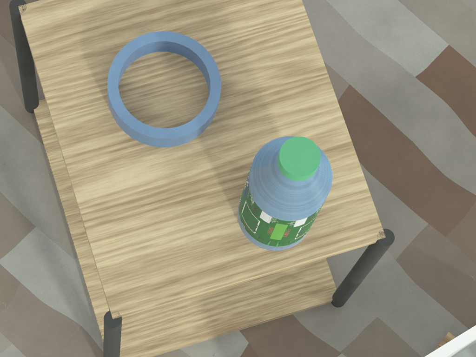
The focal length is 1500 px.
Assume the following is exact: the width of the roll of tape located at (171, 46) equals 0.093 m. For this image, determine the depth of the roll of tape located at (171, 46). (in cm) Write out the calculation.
Physical size ≈ 9.3 cm (from the question)
Endpoints: (107, 89), (221, 89)
Size in the image = 221 − 107 = 114 px
Distance = focal length × physical size ÷ size in the image = 1500 × 9.3 ÷ 114 = 122.4 cm
